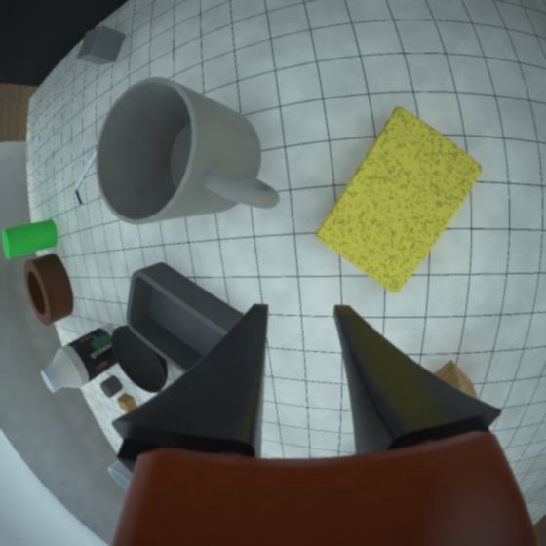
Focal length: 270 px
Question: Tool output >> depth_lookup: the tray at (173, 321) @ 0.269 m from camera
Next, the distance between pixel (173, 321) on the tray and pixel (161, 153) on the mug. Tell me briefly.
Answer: I get 0.167 m.

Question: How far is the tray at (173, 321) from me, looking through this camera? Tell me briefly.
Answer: Depth: 0.269 m.

